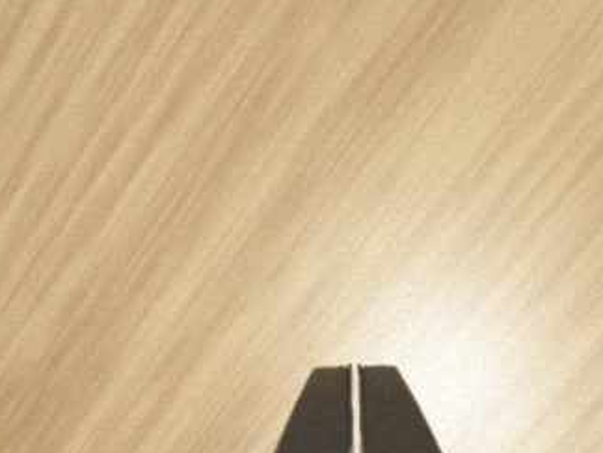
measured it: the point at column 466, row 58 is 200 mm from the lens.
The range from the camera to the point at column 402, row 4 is 197 mm.
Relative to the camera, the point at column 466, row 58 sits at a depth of 200 mm.
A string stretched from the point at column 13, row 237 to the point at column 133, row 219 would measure 33 mm.
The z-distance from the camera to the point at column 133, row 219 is 218 mm.
